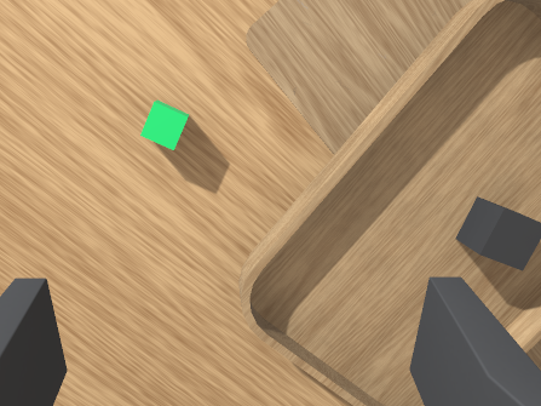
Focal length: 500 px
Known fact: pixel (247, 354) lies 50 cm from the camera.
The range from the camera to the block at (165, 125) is 41 cm.
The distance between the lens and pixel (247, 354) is 50 cm.
